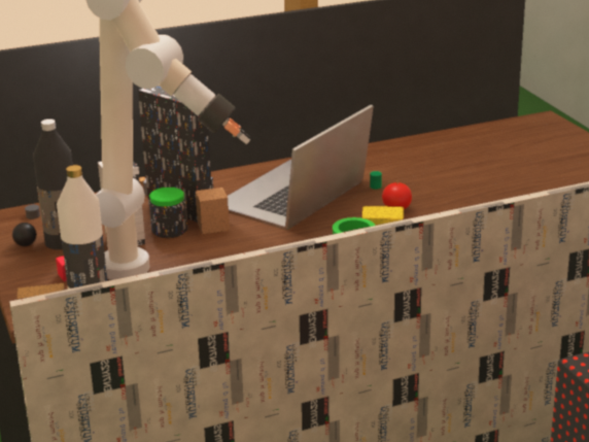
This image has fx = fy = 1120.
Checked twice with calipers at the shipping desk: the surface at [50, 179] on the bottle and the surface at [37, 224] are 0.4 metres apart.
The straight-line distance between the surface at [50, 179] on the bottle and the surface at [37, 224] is 0.4 metres.
